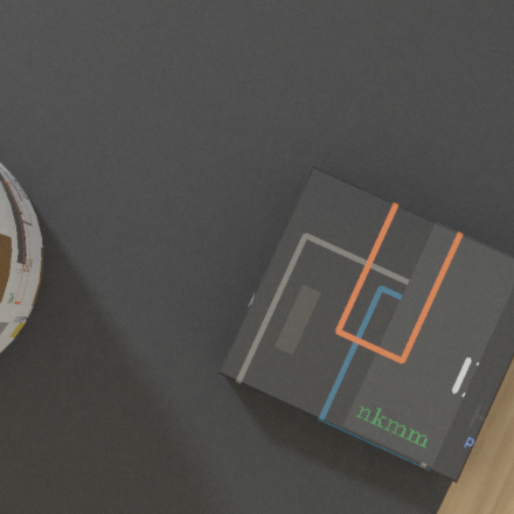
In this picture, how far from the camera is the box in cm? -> 46.2 centimetres
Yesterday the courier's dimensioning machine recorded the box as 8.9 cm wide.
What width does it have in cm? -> 8.9 centimetres
